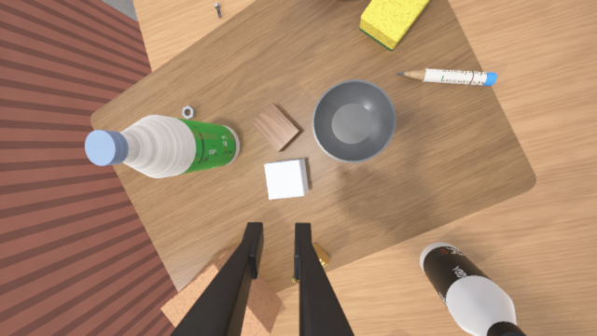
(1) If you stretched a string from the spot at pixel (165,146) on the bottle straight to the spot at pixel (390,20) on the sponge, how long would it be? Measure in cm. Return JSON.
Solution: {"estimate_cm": 31}
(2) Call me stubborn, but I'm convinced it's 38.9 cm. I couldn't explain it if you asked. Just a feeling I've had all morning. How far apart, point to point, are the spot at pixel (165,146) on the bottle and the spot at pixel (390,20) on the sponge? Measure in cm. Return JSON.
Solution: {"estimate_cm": 31}
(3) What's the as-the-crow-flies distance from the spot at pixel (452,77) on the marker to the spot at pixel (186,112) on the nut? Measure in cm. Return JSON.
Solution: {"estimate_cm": 40.5}
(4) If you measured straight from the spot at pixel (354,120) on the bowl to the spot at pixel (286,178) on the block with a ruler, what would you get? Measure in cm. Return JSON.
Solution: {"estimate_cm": 13.3}
